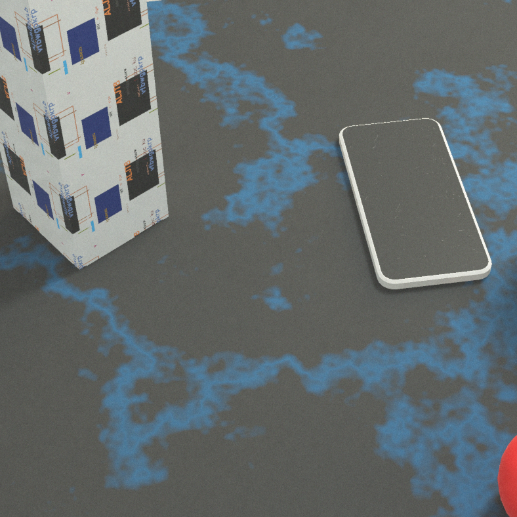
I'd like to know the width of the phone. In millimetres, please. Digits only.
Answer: 72
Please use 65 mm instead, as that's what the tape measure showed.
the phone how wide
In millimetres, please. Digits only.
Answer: 65
